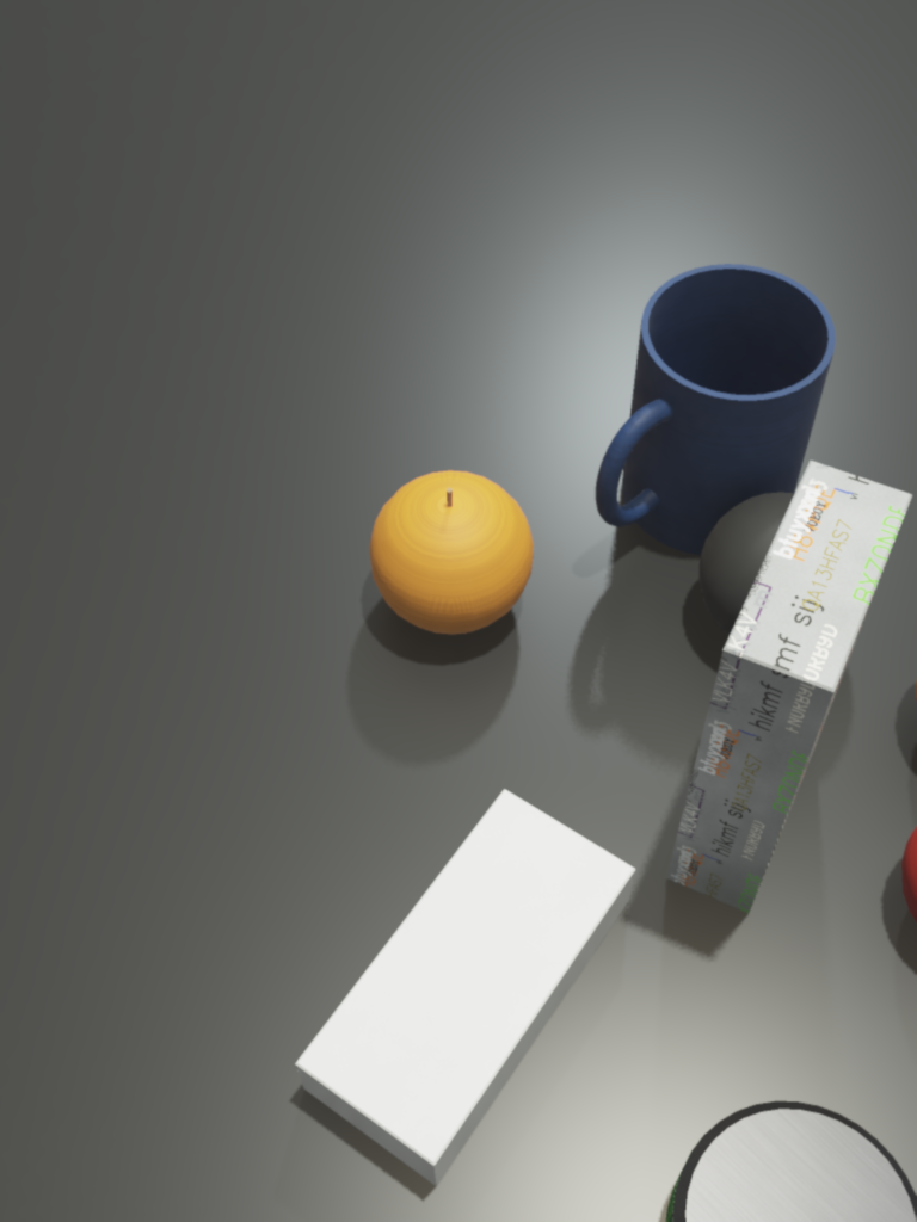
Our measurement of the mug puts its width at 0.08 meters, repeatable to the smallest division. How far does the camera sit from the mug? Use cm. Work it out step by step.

Real span = 8.0 cm (given)
Endpoints: (634, 384), (809, 434)
Span in the image = √((809 − 634)² + (434 − 384)²) = 182 px
Focal length ≈ 1420 px
Distance from the camera = focal length × real span / span in the image = 1420 × 8.0 / 182 = 62.4 cm
